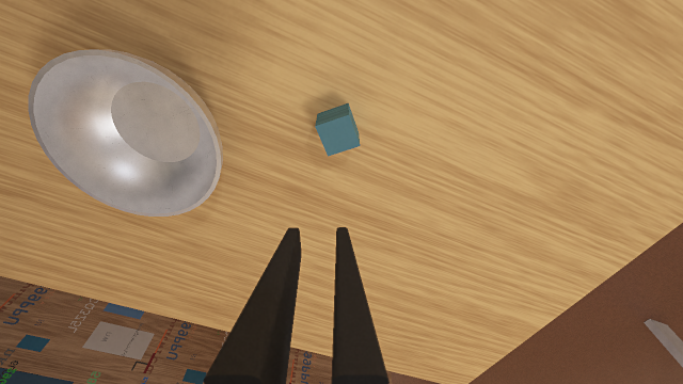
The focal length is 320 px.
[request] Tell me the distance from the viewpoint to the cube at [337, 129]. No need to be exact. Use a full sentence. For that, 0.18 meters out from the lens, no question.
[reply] The scene depth at the cube at [337, 129] is 0.18 meters.
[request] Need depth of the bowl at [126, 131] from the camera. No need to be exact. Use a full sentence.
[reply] The bowl at [126, 131] is at a depth of 0.2 meters.
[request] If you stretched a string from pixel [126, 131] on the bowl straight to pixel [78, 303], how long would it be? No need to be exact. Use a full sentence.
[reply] The direct distance between pixel [126, 131] on the bowl and pixel [78, 303] works out to 0.38 meters.
